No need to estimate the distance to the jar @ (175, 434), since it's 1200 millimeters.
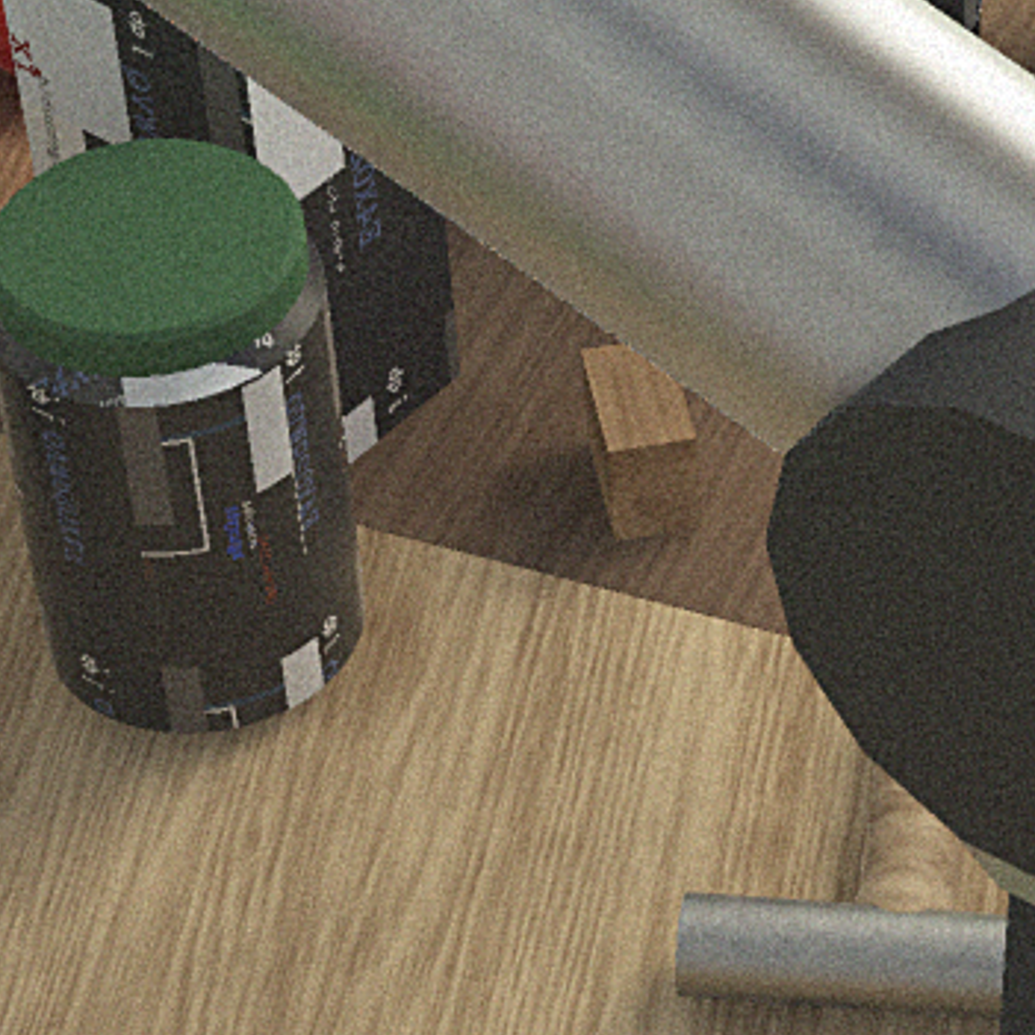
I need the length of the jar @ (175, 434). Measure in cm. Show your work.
Distance ≈ 120.0 cm (from the question)
Edge pixels: (134, 143), (207, 728)
Span in the image = √((207 − 134)² + (728 − 143)²) = 590 px
Focal length ≈ 4350 px
Physical span = distance × span in the image ÷ focal length = 120.0 × 590 ÷ 4350 = 16.3 cm
